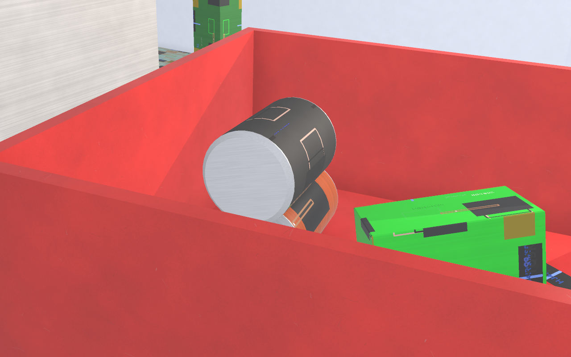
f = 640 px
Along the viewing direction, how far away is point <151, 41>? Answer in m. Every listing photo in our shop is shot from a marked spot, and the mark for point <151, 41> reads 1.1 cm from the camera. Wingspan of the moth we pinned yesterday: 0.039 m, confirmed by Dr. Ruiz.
1.1 cm can't be right. It looks like about 1.085 m.

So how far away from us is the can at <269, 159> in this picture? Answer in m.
0.457 m

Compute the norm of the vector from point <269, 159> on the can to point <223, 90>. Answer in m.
0.208 m

